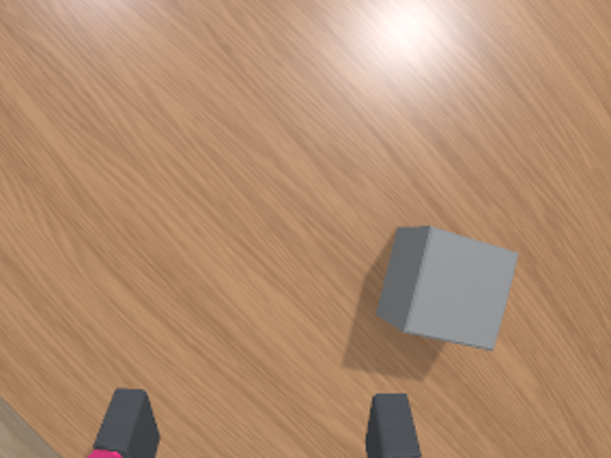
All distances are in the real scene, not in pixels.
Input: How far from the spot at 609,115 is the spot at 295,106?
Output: 229 mm
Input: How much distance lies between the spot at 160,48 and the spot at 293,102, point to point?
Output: 83 mm
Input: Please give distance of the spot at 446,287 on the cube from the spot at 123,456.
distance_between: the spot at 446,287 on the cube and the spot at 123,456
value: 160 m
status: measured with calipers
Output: It looks closer to 162 mm, so I'd double-check that 160 m.
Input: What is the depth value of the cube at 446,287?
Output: 210 mm
